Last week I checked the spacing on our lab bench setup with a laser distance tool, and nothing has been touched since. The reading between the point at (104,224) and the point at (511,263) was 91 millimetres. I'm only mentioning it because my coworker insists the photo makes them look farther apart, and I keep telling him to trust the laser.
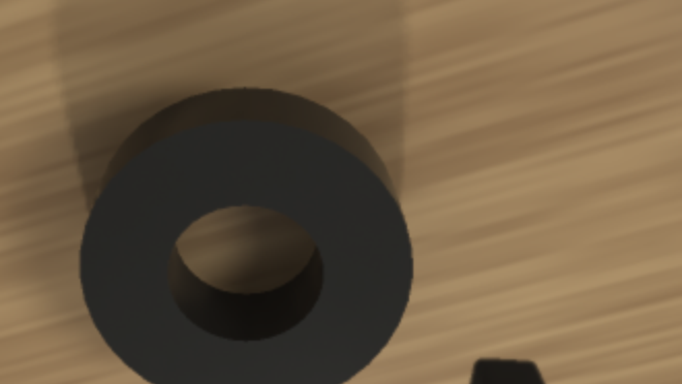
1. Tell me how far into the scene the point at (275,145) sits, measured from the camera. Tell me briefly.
Depth: 180 millimetres.
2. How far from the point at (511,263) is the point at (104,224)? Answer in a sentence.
It's 91 millimetres.
